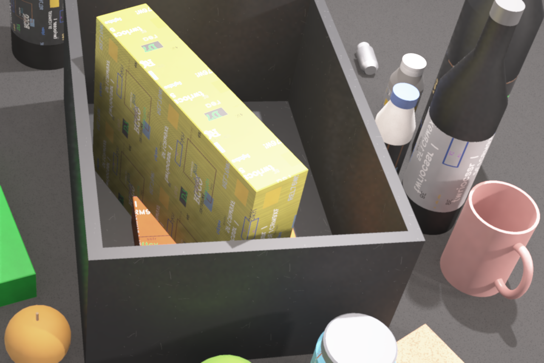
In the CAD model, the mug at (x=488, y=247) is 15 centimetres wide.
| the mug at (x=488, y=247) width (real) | 15 centimetres. |
